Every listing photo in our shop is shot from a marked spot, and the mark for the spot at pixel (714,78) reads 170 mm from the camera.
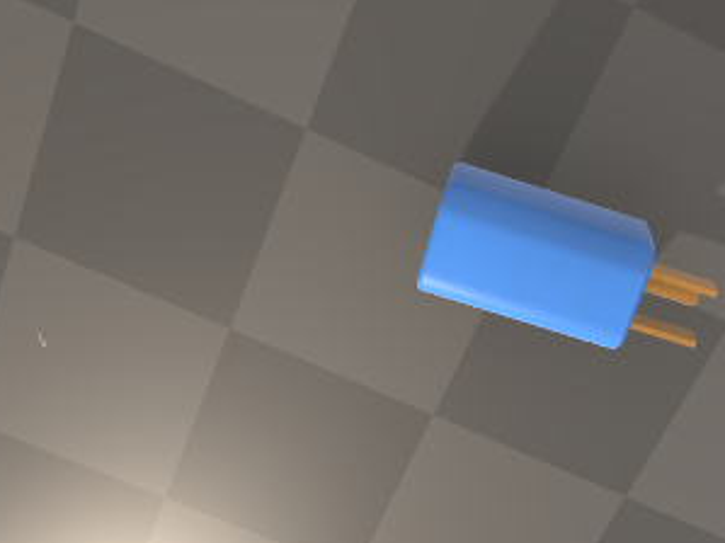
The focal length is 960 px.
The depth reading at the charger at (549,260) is 163 mm.
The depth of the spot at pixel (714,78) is 170 mm.
